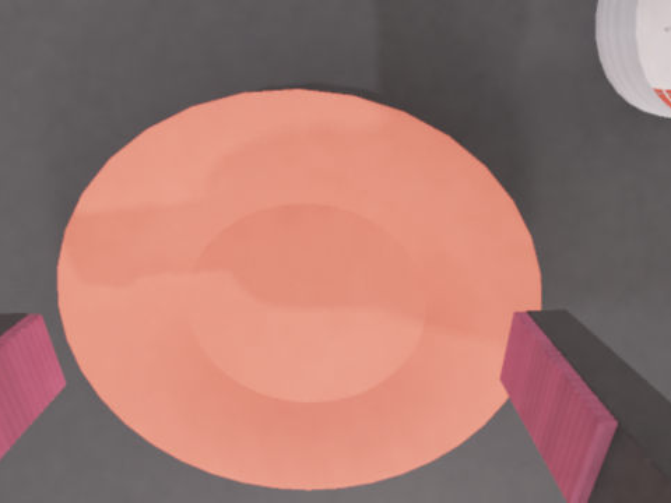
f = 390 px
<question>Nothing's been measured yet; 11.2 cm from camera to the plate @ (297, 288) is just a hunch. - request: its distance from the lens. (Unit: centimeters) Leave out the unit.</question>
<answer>12.7</answer>
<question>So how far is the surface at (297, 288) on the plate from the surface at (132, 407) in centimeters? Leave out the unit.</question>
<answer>6.9</answer>
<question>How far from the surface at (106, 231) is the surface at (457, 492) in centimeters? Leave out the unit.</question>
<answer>18.1</answer>
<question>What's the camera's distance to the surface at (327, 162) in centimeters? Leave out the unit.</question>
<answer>10.1</answer>
